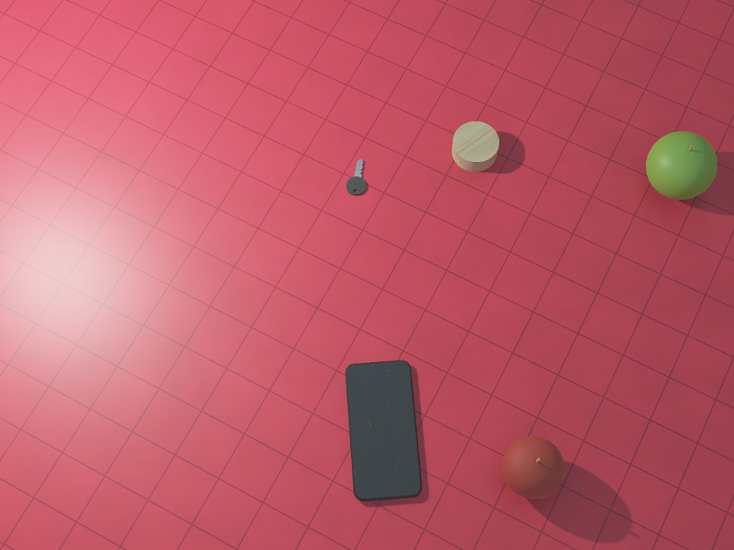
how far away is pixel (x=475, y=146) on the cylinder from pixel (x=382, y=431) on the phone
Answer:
346 mm
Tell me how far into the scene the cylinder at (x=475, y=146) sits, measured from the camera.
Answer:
1228 mm
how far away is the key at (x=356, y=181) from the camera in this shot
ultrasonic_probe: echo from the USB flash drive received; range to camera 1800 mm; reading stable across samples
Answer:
1237 mm
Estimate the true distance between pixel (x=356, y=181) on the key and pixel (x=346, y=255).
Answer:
92 mm
